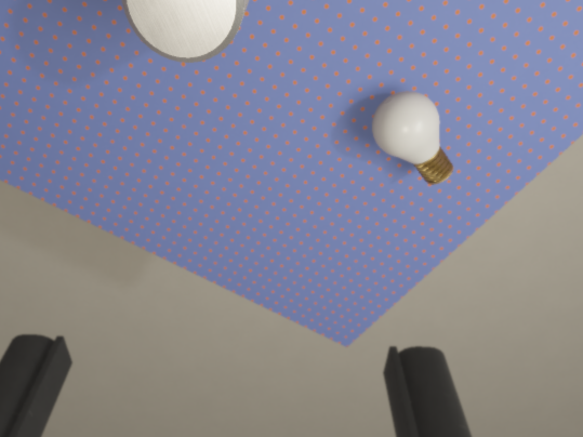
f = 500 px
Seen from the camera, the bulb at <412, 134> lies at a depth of 38 centimeters.
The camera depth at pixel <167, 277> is 144 centimeters.
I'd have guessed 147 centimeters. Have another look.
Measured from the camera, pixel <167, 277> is 144 centimeters away.
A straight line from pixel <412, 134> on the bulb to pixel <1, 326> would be 163 centimeters long.
